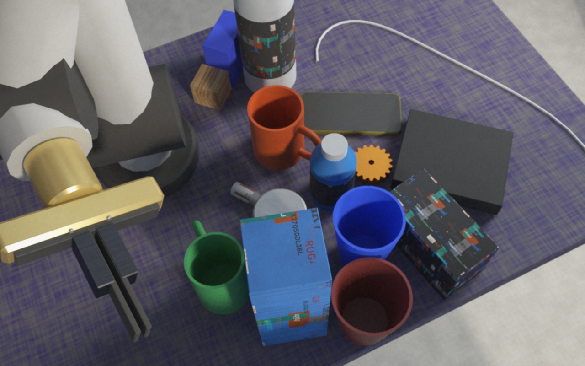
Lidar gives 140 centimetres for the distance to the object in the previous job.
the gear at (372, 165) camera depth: 79 centimetres
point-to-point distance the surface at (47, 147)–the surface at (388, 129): 45.4 centimetres
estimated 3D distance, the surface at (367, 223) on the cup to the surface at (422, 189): 7.9 centimetres
